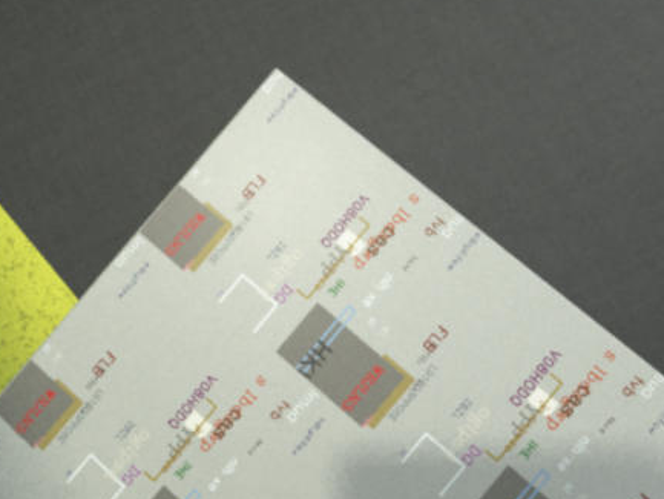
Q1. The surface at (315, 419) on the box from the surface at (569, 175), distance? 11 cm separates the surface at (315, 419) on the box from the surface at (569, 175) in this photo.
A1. You said it's 11 cm.

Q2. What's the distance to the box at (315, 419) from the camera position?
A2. 13.6 cm.

